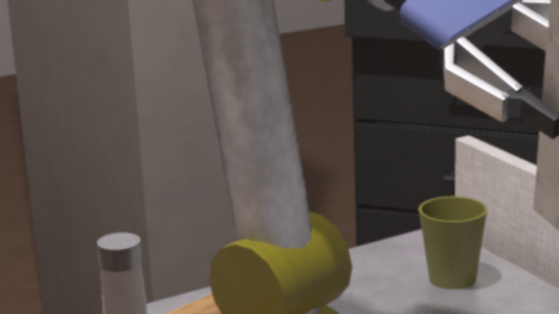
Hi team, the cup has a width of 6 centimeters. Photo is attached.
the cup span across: 6 centimeters
